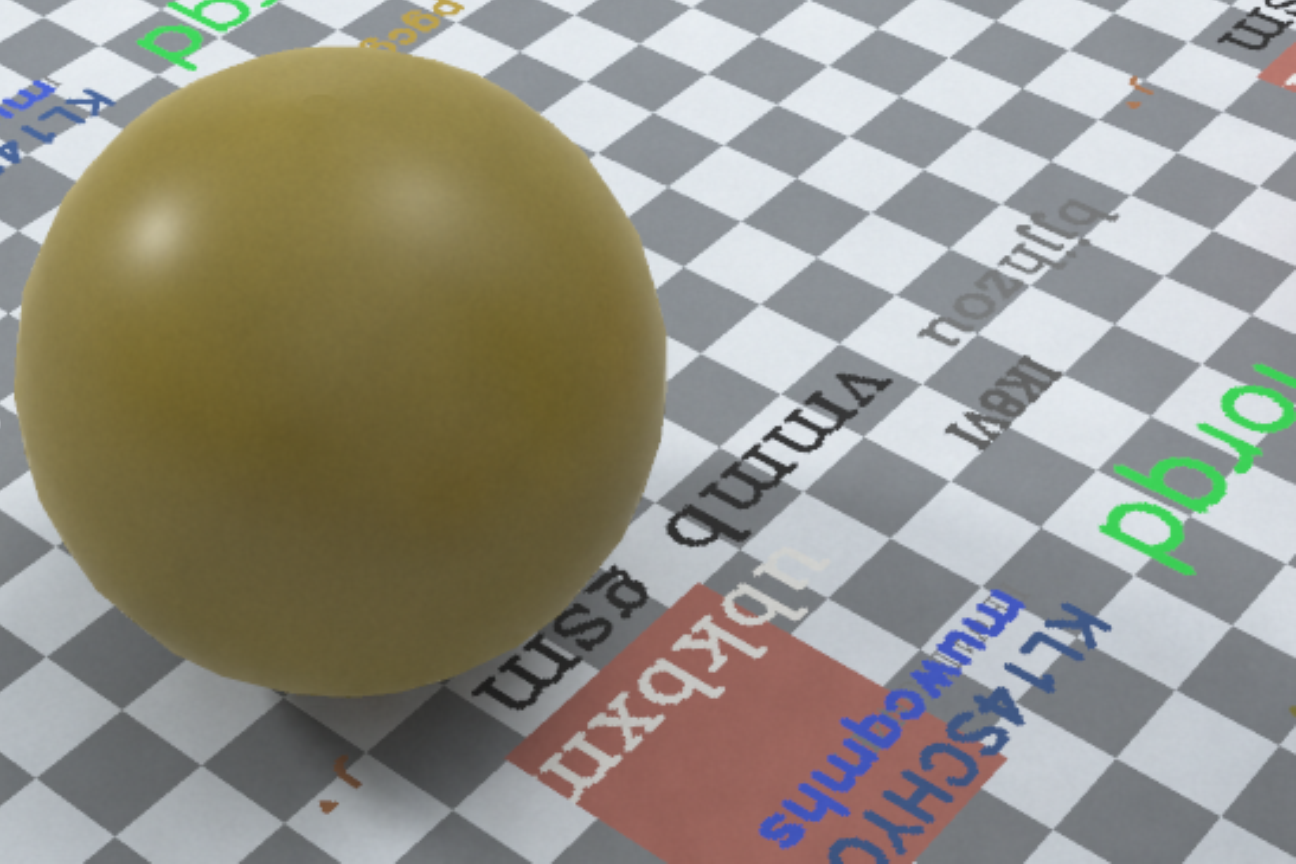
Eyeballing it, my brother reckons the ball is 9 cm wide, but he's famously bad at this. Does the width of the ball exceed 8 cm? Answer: No
